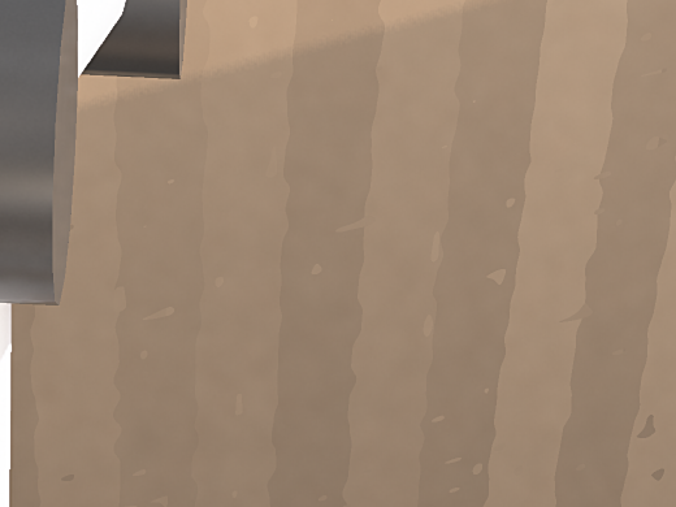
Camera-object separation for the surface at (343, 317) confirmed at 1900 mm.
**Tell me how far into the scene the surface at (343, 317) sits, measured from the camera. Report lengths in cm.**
It's 190 cm away.

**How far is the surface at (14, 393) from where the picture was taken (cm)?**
That's 183.4 cm.

